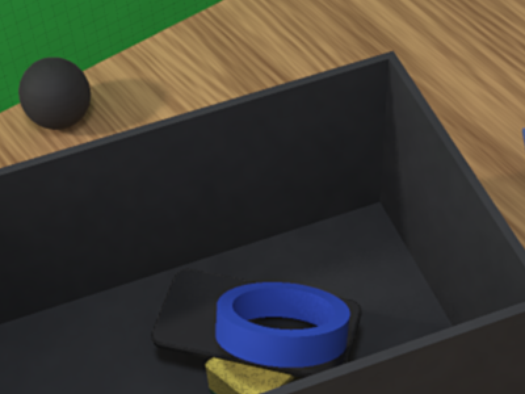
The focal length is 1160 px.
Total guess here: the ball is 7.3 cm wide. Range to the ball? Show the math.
Real span ≈ 6.4 cm
Opposite edges: (29, 67), (80, 119)
Apparent span = √((80 - 29)² + (119 - 67)²) = 73 px
Depth = focal length · real span / apparent span = 1160 · 6.4 / 73 = 101.7 cm
